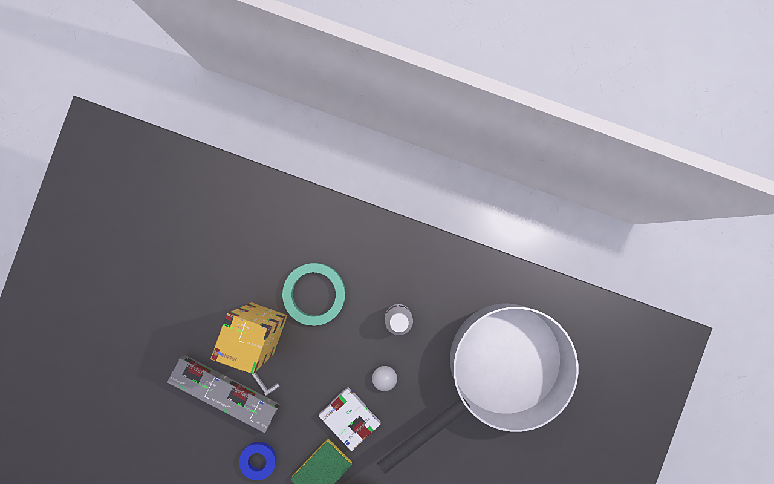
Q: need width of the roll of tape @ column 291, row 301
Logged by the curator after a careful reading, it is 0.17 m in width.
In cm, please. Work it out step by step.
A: Real span = 17.0 cm (from the question)
Answer: 17.0 cm
